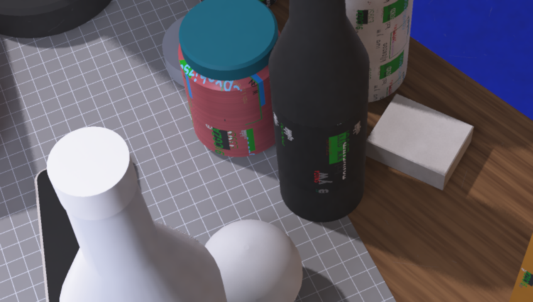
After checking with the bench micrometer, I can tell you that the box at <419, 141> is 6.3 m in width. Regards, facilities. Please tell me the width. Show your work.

6.3 m can't be right, so I'll go by the picture.
Distance ≈ 69.1 cm
Endpoints: (378, 122), (460, 159)
Span in the image = √((460 − 378)² + (159 − 122)²) = 90 px
Focal length ≈ 980 px
Physical span = distance × span in the image ÷ focal length = 69.1 × 90 ÷ 980 = 6.3 cm
